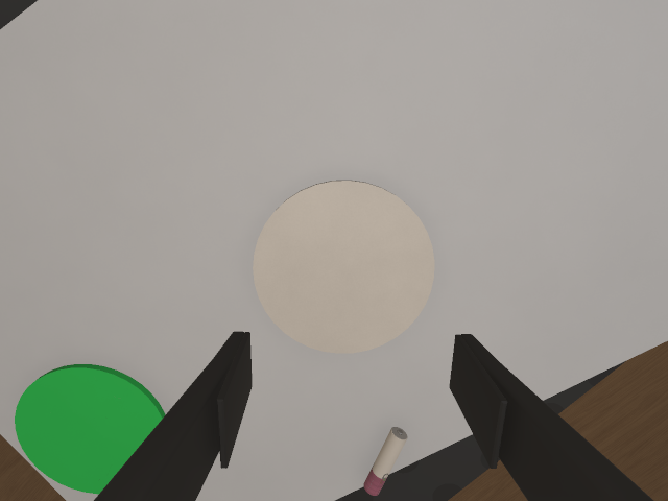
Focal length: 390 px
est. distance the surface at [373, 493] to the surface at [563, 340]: 6in
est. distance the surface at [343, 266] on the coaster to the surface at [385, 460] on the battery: 5in
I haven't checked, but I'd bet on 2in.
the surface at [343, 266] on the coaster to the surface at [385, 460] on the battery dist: 5in
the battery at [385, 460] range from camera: 9in
